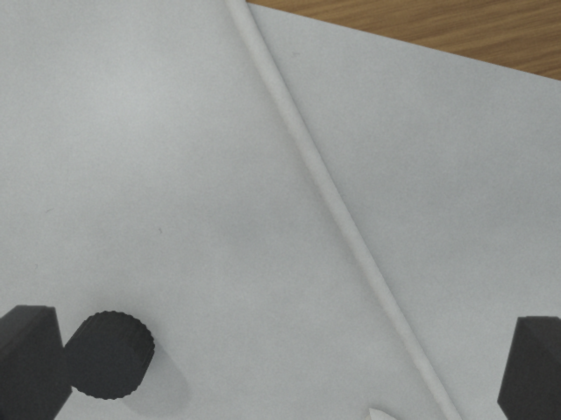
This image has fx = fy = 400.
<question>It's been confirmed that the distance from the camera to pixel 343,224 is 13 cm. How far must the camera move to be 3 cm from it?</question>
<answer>Going by the figure you gave, it's 10 cm.</answer>
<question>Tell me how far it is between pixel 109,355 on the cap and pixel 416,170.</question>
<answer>As the crow flies, pixel 109,355 on the cap to pixel 416,170 is 12.2 cm.</answer>
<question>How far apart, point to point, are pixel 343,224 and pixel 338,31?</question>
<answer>Measured point to point, pixel 343,224 and pixel 338,31 are 5.8 cm apart.</answer>
